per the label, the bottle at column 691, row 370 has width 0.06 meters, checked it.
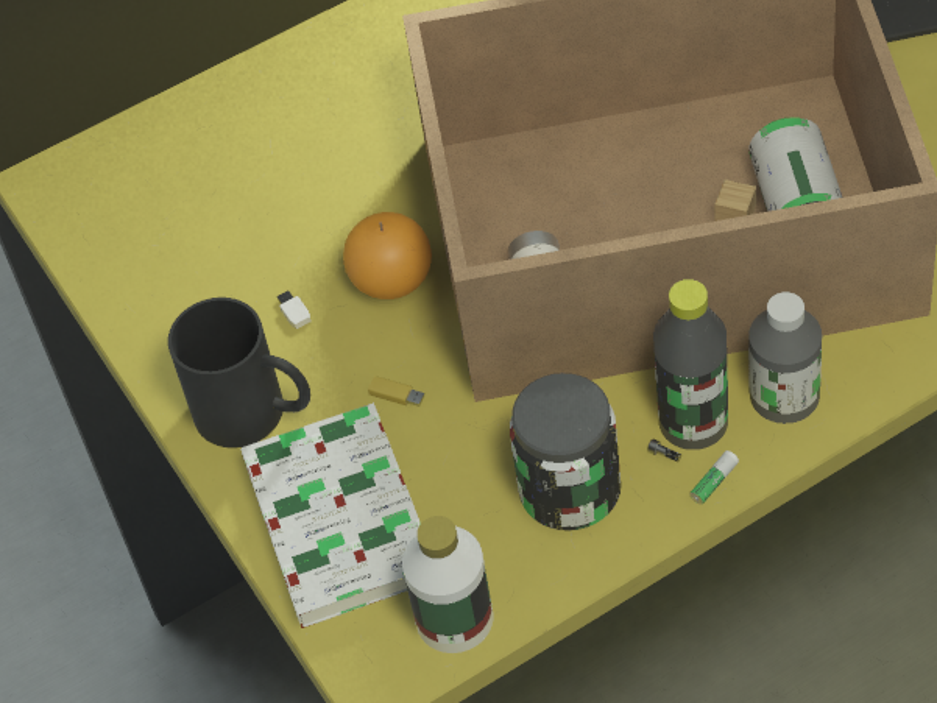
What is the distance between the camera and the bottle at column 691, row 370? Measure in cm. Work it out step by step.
True span ≈ 6.0 cm, as given
Edges: (654, 366), (728, 363)
Span in the image = √((728 − 654)² + (366 − 363)²) = 74 px
Focal length ≈ 2350 px
Depth = focal length × true span ÷ span in the image = 2350 × 6.0 ÷ 74 = 190.5 cm
